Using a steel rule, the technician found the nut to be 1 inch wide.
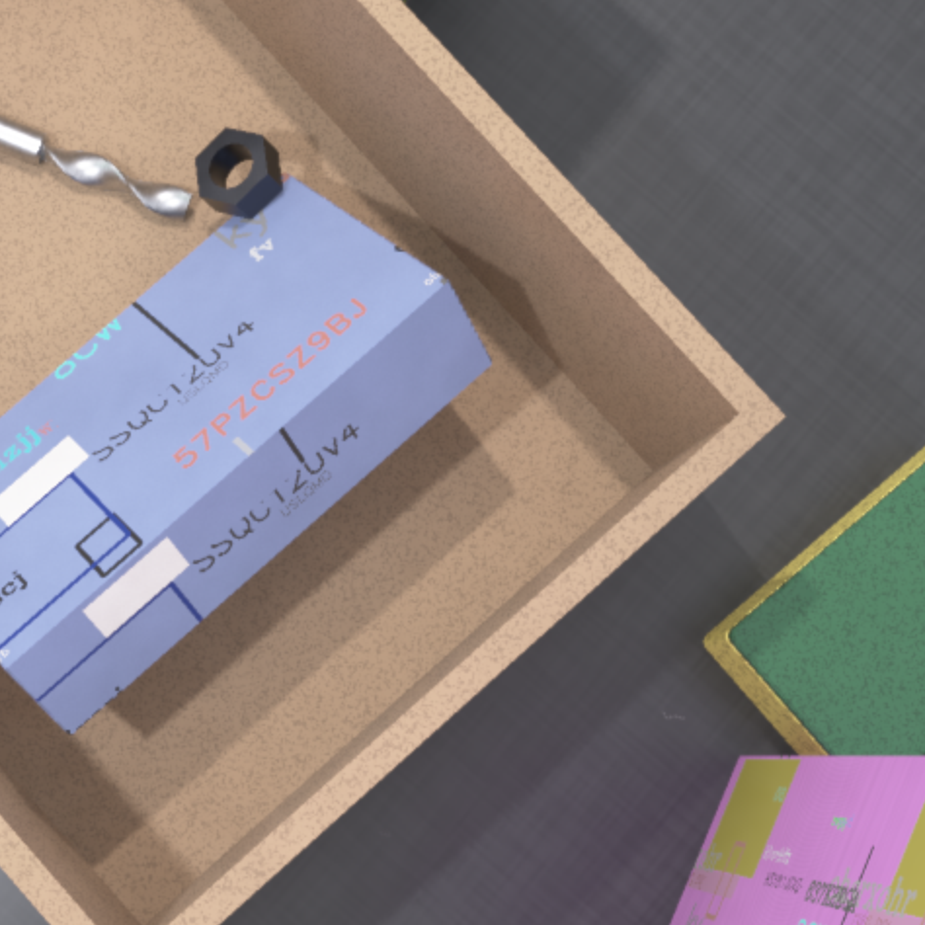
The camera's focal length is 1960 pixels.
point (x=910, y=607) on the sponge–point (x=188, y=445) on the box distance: 9 inches
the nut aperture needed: 1 inch
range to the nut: 24 inches
